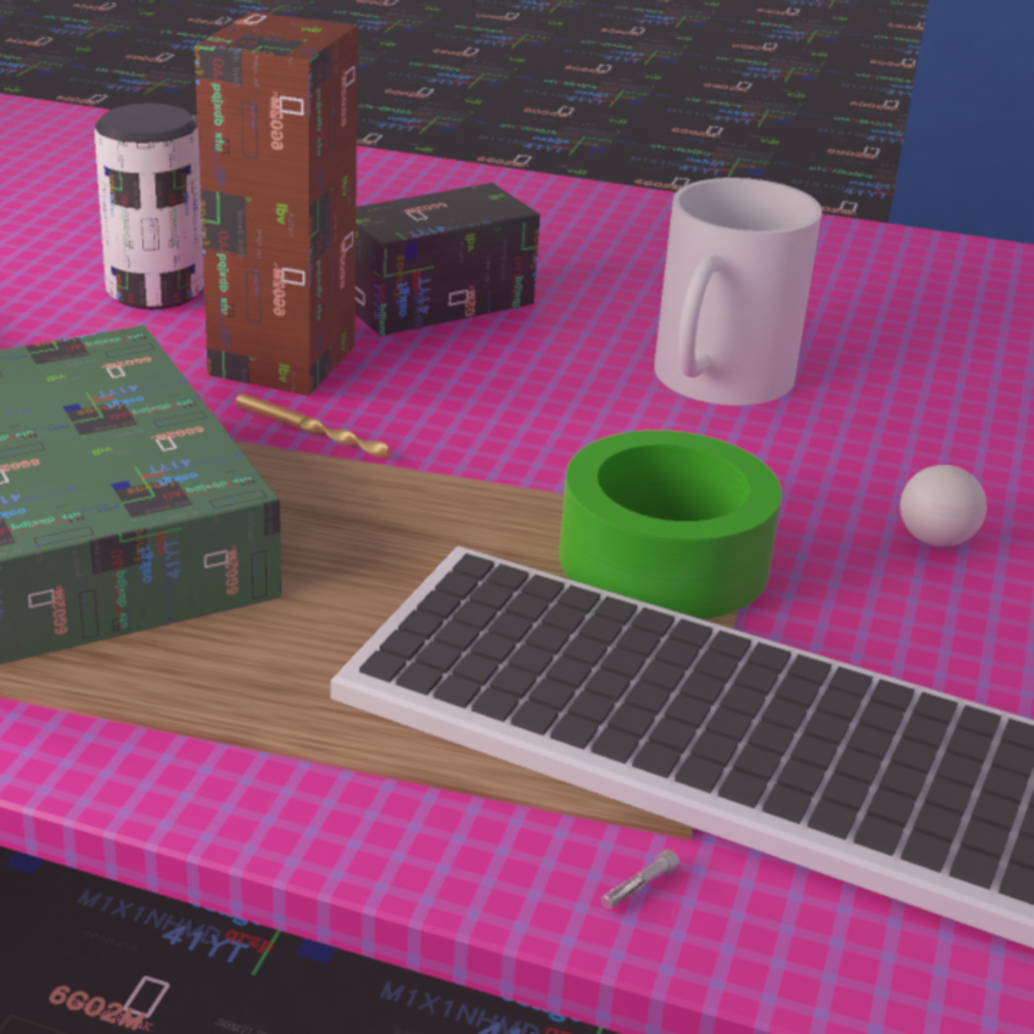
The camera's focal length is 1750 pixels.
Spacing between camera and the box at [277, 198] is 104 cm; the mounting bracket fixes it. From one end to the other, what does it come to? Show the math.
Depth ~ 104.0 cm (from the question)
Edges: (273, 388), (277, 16)
Apparent size = sqrt((277 - 273)**2 + (388 - 16)**2) = 372 px
True size = depth * apparent size / focal length = 104.0 * 372 / 1750 = 22.1 cm
